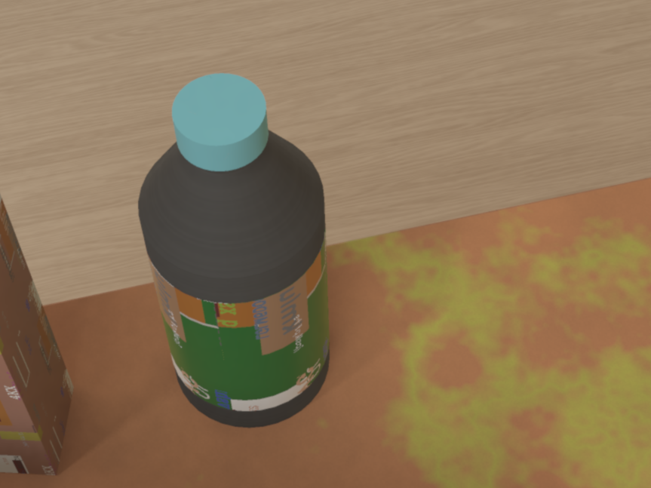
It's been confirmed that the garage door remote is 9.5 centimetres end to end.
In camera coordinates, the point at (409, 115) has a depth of 144.2 centimetres.
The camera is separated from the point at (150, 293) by 56.5 centimetres.
